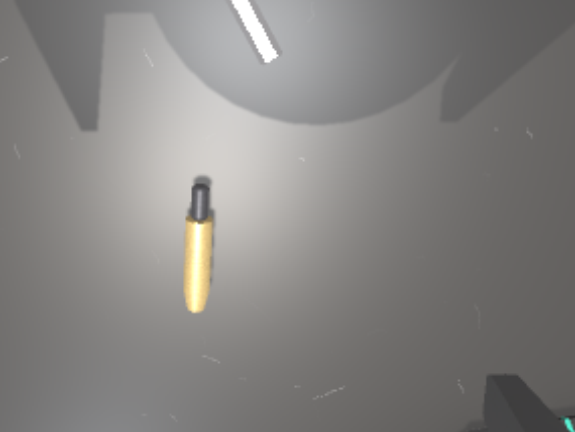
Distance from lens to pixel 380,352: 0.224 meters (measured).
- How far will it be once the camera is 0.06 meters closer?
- 0.164 meters.
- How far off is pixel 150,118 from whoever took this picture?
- 0.193 meters.
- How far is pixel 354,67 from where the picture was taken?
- 0.19 meters.
